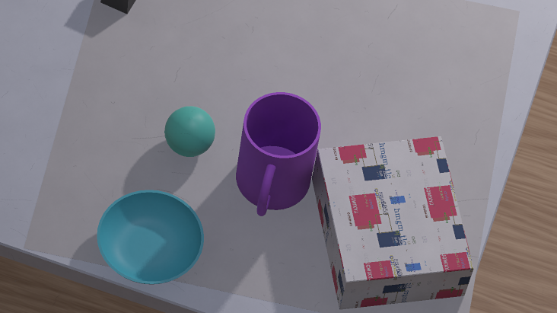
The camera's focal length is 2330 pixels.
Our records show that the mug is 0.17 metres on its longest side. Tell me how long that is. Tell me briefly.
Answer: The longest visible dimension of the mug is 0.17 metres.
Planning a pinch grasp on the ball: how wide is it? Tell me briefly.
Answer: The ball measures 0.07 metres across.
